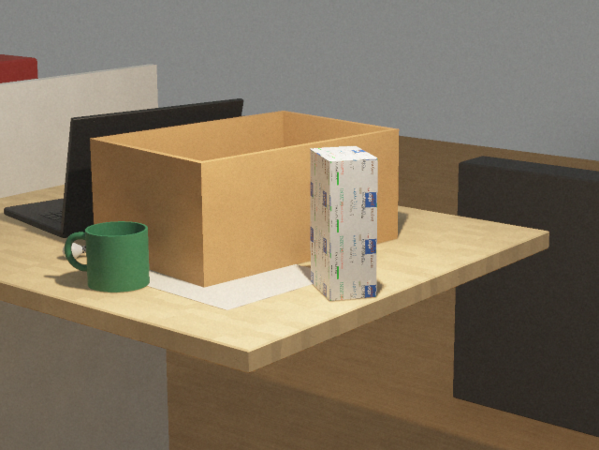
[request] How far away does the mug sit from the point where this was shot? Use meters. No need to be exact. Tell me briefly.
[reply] The camera is separated from the mug by 1.7 meters.
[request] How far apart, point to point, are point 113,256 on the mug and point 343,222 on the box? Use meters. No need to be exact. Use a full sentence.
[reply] The 3D distance between point 113,256 on the mug and point 343,222 on the box comes to 0.3 meters.
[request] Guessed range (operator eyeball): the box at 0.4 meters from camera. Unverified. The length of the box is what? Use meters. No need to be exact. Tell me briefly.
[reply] Along its longest axis, the box measures 0.2 meters.
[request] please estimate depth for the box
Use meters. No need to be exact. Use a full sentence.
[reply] The distance between the lens and the box is 1.6 meters.
